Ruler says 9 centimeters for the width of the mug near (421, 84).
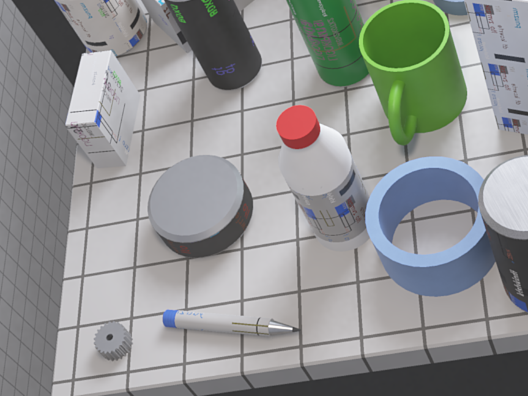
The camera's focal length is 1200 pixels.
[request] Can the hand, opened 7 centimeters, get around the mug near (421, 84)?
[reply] No
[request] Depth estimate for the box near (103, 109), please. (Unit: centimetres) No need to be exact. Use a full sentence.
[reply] The box near (103, 109) sits 133 centimeters from the camera.
